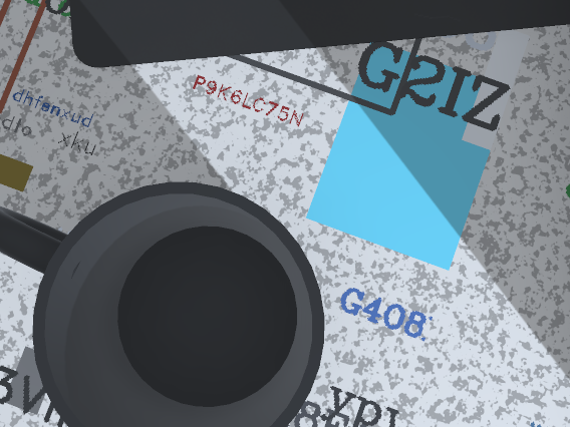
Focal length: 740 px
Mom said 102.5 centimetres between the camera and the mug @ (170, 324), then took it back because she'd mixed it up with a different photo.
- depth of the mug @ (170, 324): 26.6 centimetres
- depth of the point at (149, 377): 26.4 centimetres
